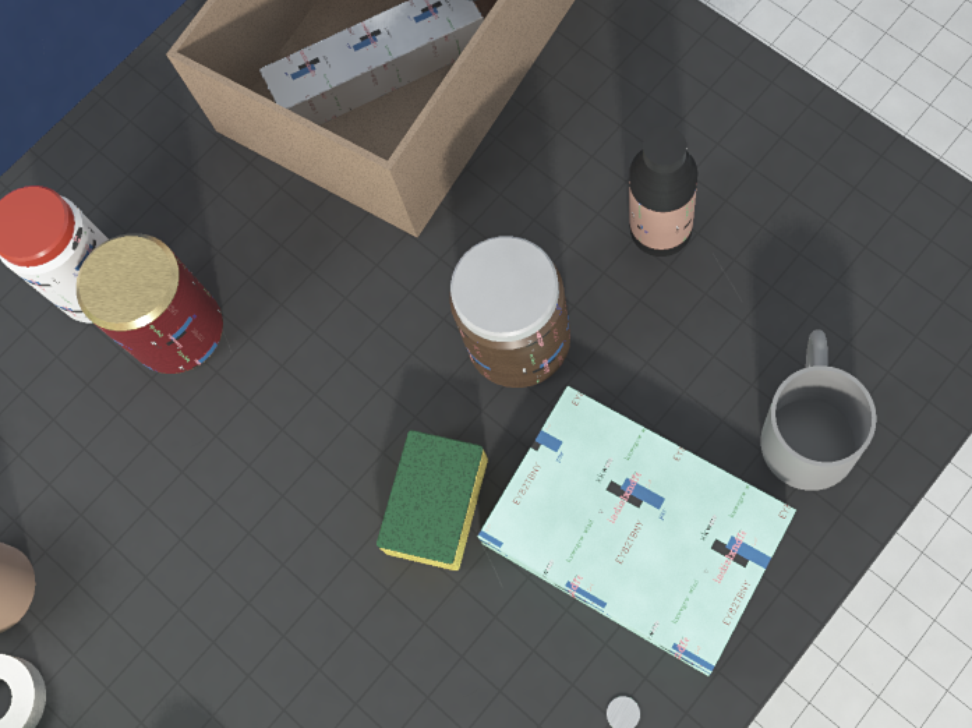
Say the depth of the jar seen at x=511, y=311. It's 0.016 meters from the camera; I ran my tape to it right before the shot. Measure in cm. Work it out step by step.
0.016 meters can't be right, so I'll go by the picture.
Real span ≈ 7.6 cm
Endpoints: (459, 329), (563, 294)
Apparent span = √((563 − 459)² + (329 − 294)²) = 110 px
Focal length ≈ 1260 px
Depth = focal length × real span / apparent span = 1260 × 7.6 / 110 = 87.1 cm
